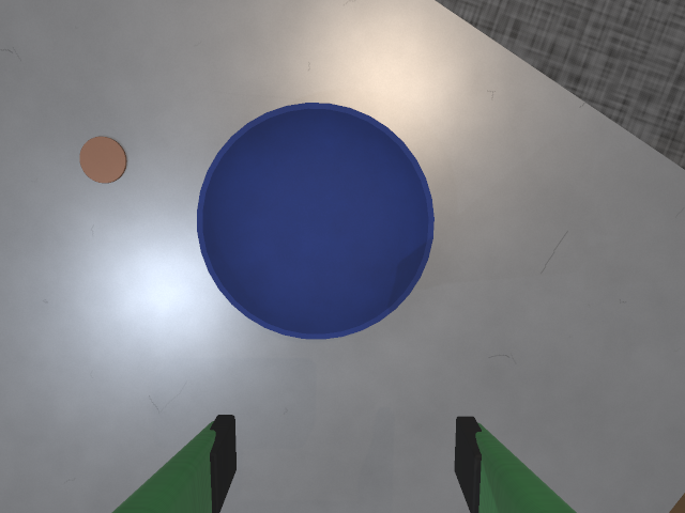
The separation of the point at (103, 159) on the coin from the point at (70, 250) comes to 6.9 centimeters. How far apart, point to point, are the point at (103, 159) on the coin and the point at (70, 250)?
6.9 centimeters
